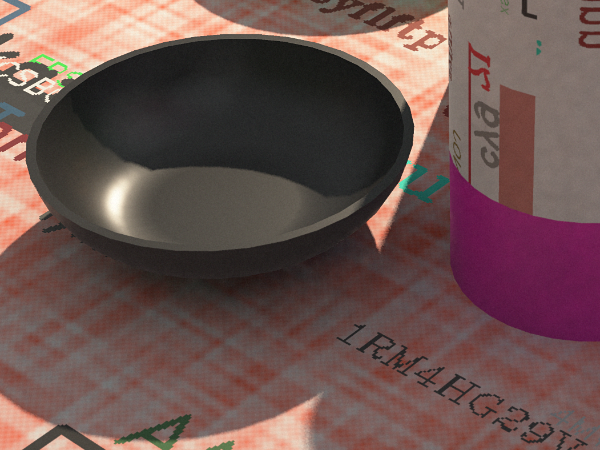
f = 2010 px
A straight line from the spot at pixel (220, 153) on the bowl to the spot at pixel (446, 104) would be 0.077 m long.
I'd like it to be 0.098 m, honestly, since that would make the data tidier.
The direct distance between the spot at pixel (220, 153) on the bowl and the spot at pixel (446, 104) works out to 0.077 m.
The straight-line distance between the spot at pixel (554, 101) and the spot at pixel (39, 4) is 0.264 m.
